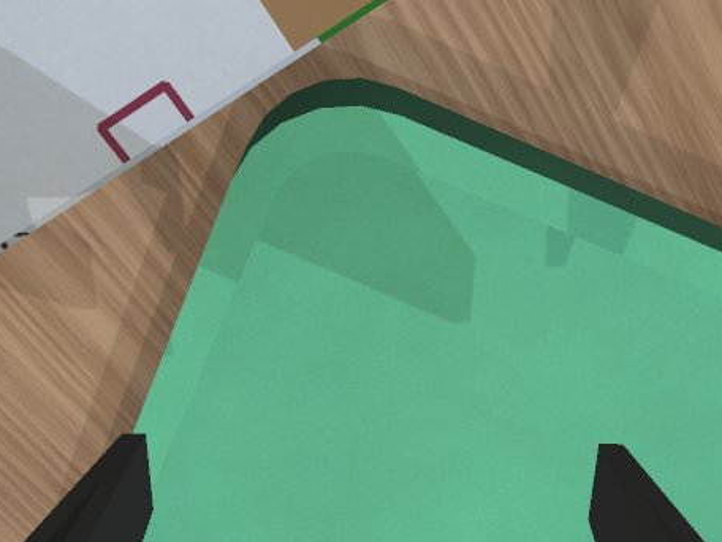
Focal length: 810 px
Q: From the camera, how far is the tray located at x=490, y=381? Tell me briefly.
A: 0.159 m.
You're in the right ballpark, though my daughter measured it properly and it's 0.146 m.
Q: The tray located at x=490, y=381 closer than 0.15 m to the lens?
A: yes
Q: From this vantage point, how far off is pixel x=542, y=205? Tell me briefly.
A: 0.115 m.
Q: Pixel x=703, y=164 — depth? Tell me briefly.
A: 0.131 m.
